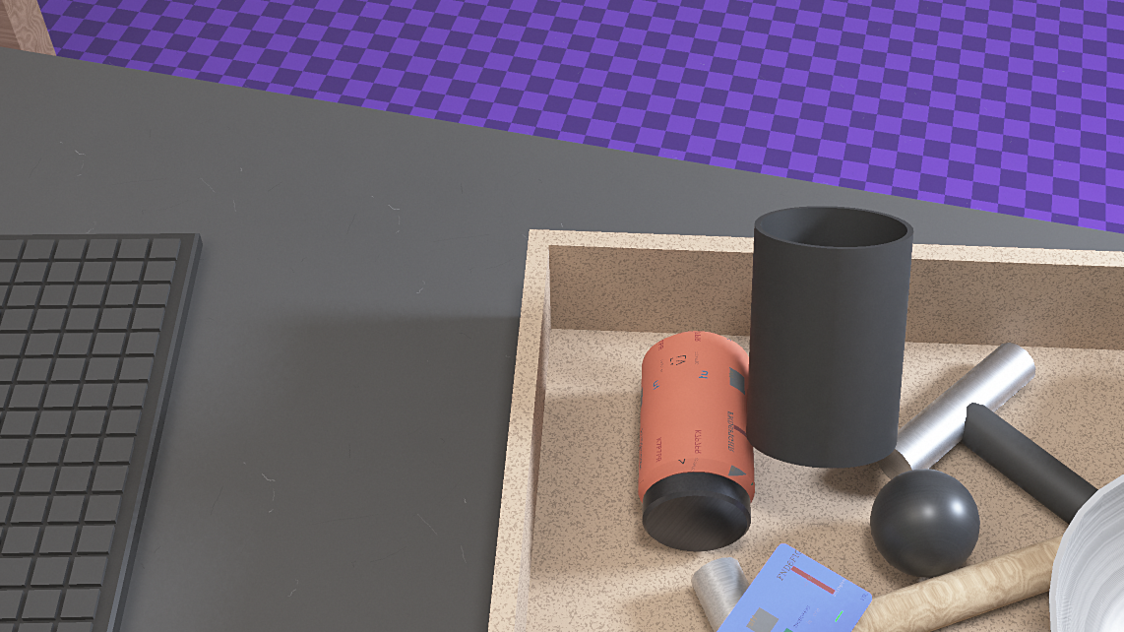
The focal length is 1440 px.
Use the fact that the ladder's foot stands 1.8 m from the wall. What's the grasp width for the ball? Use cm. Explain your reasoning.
Distance: about 72.9 cm
Edge pixels: (885, 484), (963, 561)
Apparent span = sqrt((963 - 885)^2 + (561 - 484)^2) = 110 px
Actual span = distance * apparent span / focal length = 72.9 * 110 / 1440 = 5.6 cm
